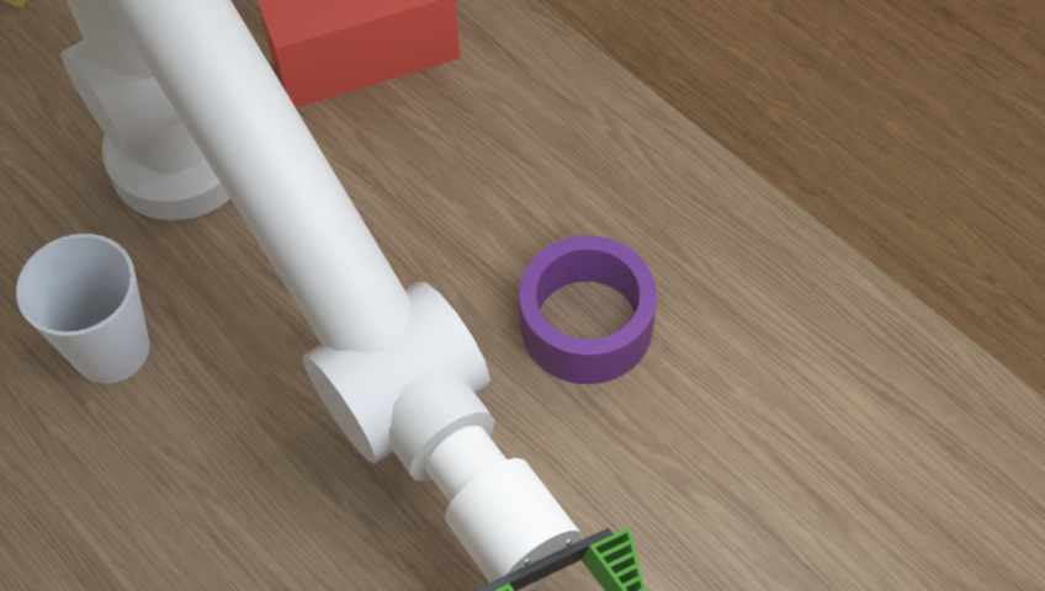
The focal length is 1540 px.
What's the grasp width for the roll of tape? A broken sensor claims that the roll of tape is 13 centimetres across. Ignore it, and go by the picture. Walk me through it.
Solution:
Depth ≈ 111.8 cm
Edge pixels: (520, 309), (654, 309)
Span in pixels = 654 − 520 = 134 px
Physical span = depth × span in pixels ÷ focal length = 111.8 × 134 ÷ 1540 = 9.7 cm
